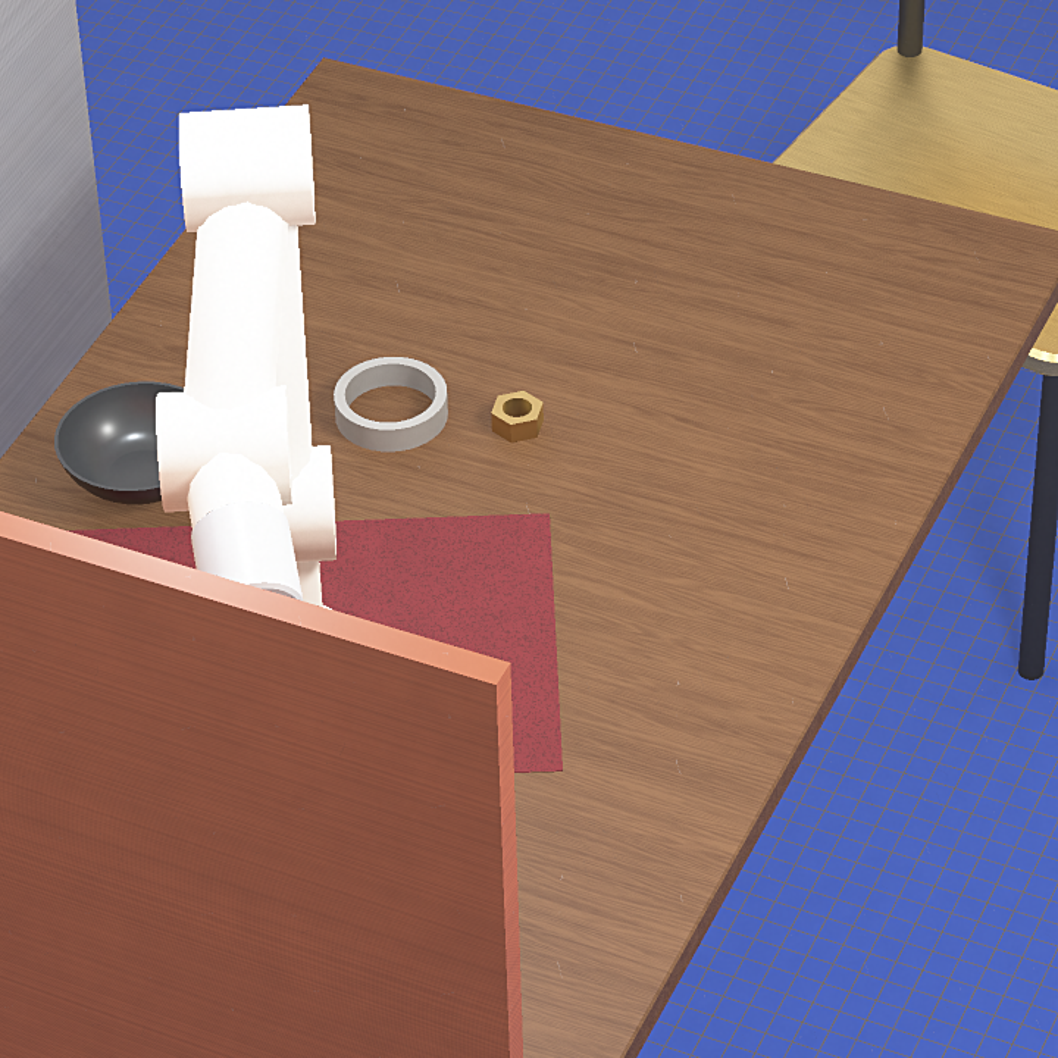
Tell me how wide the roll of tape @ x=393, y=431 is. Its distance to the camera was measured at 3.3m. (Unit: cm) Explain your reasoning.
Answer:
Distance from the camera ≈ 330.0 cm (from the question)
Endpoints: (335, 404), (447, 404)
Apparent span = 447 - 335 = 112 px
Focal length ≈ 4030 px
True span = distance from the camera · apparent span / focal length = 330.0 · 112 / 4030 = 9.2 cm
